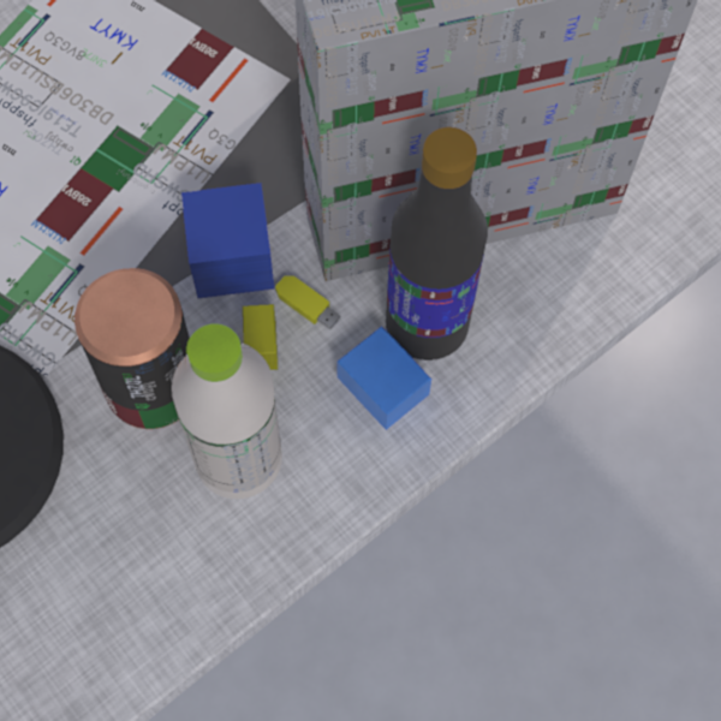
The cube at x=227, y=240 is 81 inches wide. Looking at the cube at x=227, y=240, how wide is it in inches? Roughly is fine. Roughly 2 inches. The 81 inches figure must have the wrong number or unit.
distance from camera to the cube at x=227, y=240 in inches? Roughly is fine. 37 inches.
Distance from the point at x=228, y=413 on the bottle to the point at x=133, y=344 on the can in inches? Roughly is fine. 3 inches.
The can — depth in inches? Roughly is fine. 33 inches.
